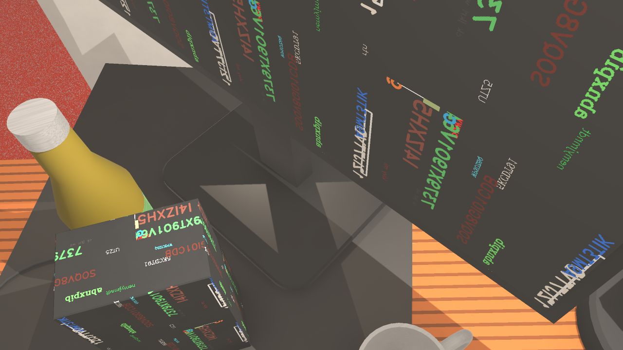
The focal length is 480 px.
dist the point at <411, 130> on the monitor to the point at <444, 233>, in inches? 3.7
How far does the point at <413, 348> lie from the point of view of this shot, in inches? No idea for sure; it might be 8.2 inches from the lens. 15.3
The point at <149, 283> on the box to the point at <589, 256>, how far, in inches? 9.9
